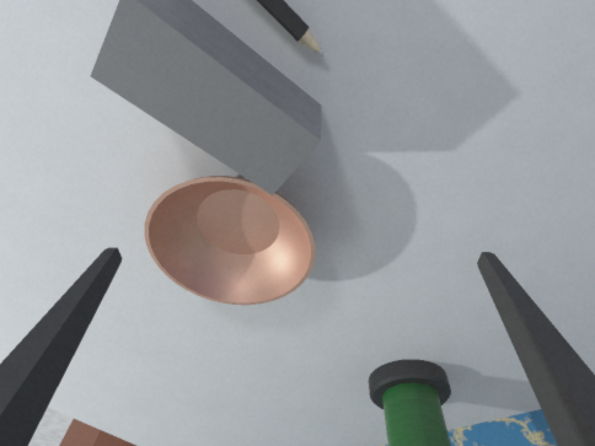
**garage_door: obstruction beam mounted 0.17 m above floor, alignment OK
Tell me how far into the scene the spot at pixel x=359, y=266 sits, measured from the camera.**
Its depth is about 0.31 m.

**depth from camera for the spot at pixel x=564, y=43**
0.197 m.

